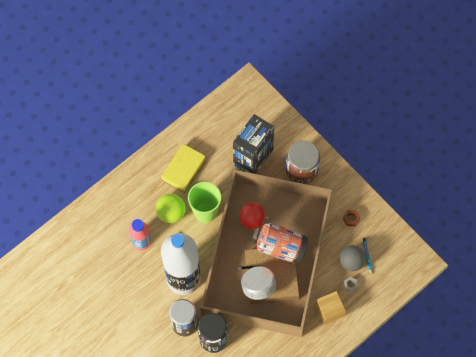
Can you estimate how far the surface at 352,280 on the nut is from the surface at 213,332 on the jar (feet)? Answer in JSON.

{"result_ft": 1.3}

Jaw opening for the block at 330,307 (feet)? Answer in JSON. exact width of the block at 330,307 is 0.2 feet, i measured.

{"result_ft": 0.2}

